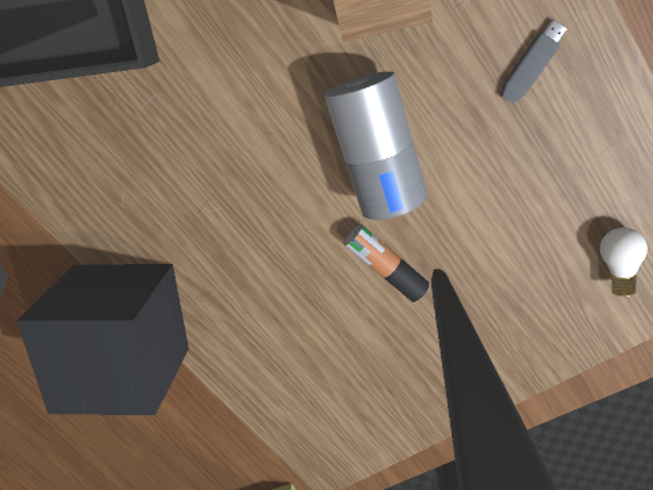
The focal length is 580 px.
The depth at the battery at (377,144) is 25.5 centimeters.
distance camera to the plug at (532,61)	26 centimeters.
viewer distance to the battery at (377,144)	25.5 centimeters.
